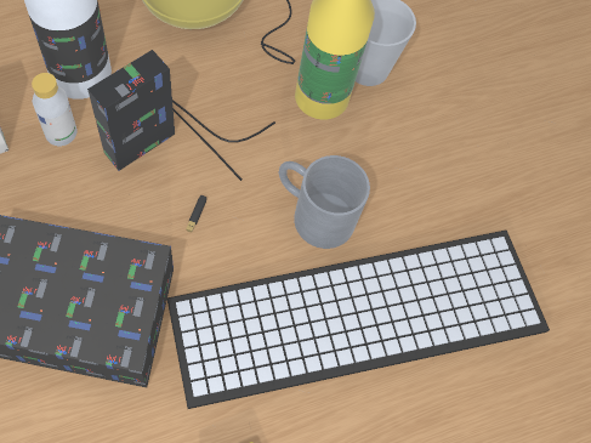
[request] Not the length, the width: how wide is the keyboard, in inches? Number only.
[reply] 5
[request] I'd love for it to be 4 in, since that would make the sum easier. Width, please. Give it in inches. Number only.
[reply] 5
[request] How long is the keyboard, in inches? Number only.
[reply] 17
